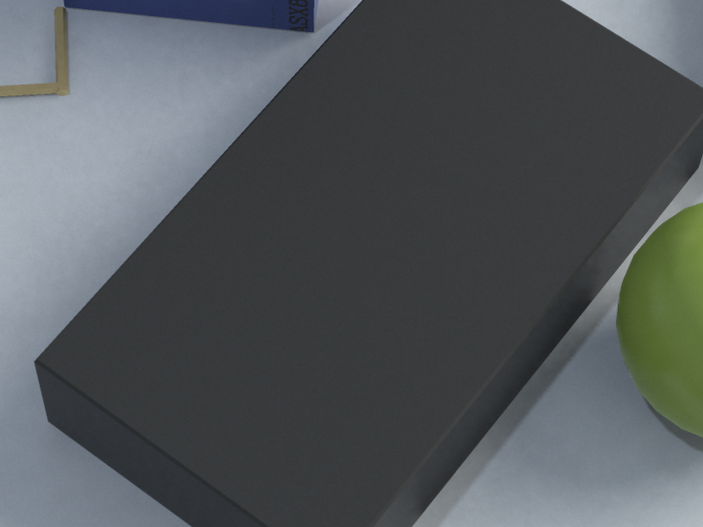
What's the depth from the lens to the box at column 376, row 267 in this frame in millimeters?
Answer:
Roughly 620 millimeters from the viewpoint.
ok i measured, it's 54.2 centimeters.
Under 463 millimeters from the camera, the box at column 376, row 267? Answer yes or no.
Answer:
No
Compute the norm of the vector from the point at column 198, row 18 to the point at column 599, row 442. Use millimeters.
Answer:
Straight line: 152 millimeters.
